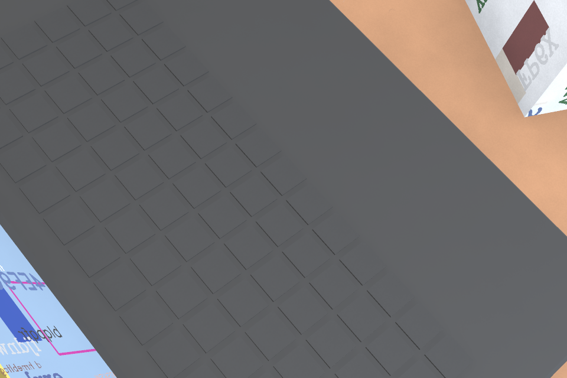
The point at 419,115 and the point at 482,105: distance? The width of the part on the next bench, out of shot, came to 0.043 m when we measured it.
0.048 m.

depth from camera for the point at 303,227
0.382 m.

